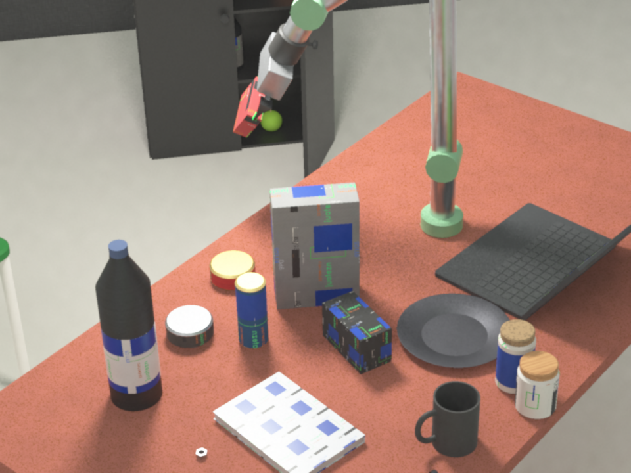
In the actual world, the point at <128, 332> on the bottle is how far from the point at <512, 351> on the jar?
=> 62 centimetres
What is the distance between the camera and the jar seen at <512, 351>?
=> 228 centimetres
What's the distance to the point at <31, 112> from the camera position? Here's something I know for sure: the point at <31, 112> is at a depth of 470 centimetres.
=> 470 centimetres
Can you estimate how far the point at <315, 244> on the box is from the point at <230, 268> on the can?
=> 20 centimetres
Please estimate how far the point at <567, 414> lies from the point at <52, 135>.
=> 201 centimetres
